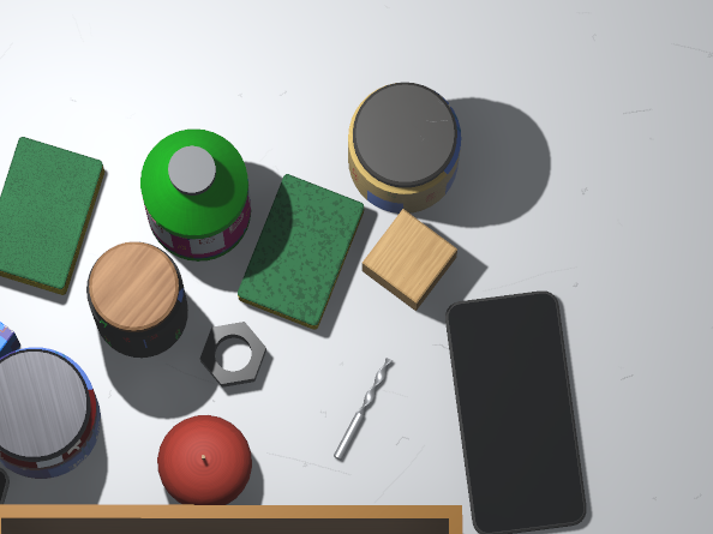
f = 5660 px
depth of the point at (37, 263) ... 3.73m
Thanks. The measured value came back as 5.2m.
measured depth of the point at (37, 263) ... 5.2m
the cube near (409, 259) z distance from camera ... 5.19m
